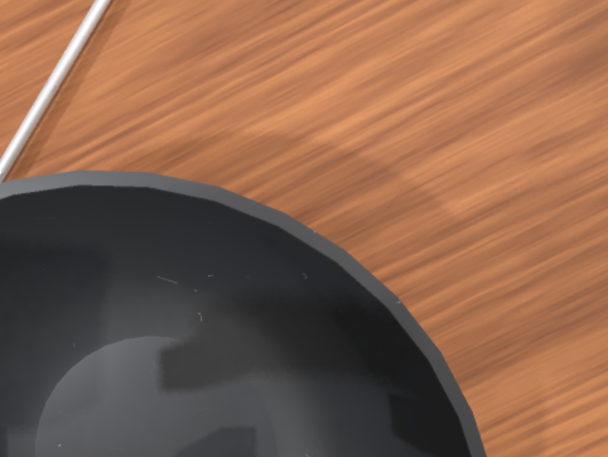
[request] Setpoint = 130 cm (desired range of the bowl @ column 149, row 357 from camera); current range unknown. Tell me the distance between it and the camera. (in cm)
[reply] Somewhere near 15.1 cm.
